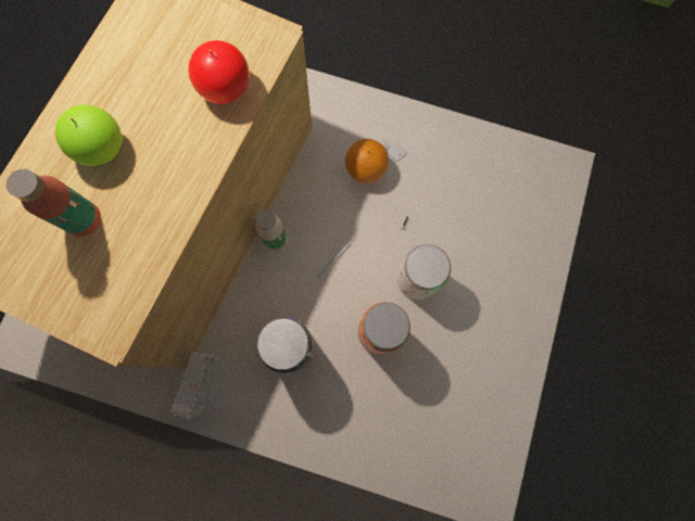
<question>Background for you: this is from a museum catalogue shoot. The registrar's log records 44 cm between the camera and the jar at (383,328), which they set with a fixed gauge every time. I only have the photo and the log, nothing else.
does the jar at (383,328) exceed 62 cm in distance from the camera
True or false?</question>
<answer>False</answer>
